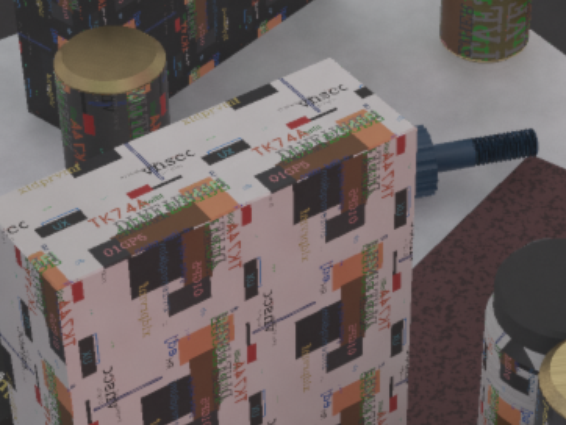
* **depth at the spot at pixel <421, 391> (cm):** 91.7
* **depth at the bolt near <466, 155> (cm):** 101.7
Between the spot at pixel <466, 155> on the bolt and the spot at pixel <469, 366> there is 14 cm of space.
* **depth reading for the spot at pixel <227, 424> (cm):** 80.2
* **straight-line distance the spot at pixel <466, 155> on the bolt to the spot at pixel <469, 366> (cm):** 14
